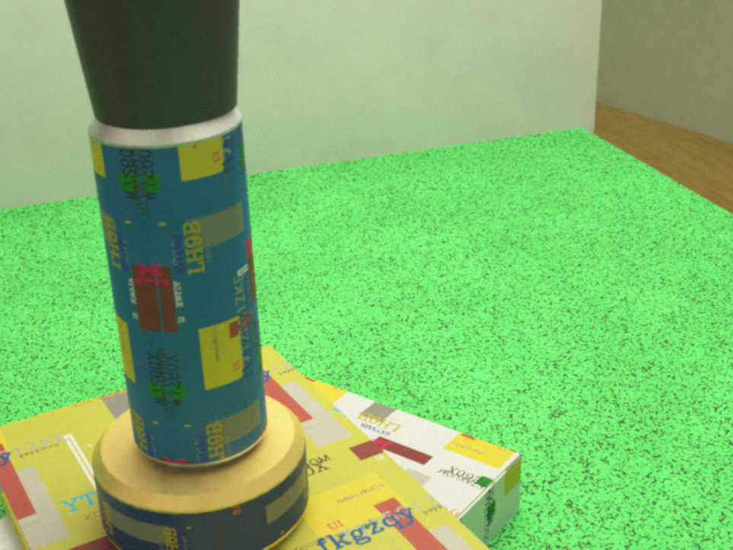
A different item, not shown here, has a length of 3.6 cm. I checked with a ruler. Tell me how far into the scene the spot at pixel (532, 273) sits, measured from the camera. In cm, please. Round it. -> 73 cm
